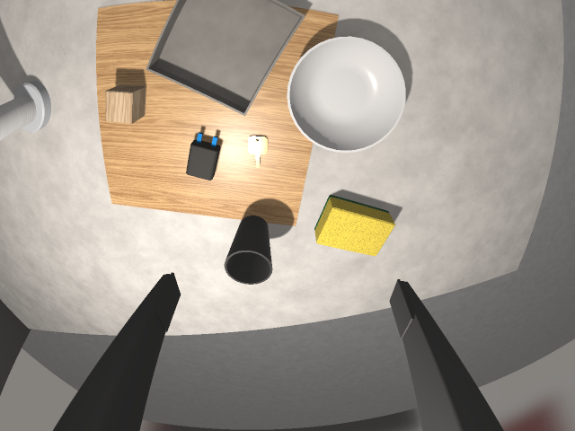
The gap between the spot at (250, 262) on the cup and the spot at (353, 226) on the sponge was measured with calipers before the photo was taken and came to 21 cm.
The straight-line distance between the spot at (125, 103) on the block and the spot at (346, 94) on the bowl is 36 cm.
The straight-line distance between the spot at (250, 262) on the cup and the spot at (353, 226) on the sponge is 21 cm.
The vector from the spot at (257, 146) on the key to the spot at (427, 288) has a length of 60 cm.
